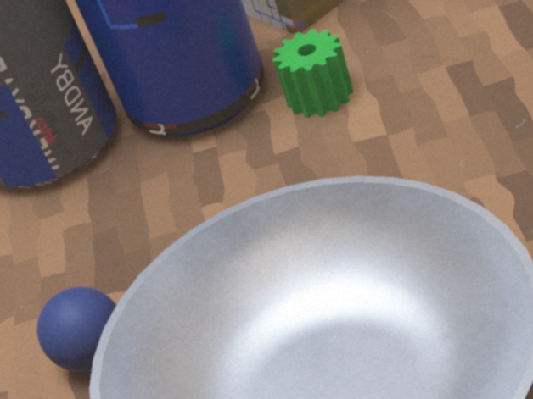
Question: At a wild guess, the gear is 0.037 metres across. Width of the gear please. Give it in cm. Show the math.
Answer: Depth ≈ 44.5 cm
Edge pixels: (280, 82), (346, 65)
Apparent size = sqrt((346 - 280)^2 + (82 - 65)^2) = 68 px
Focal length ≈ 1140 px
True size = depth * apparent size / focal length = 44.5 * 68 / 1140 = 2.7 cm
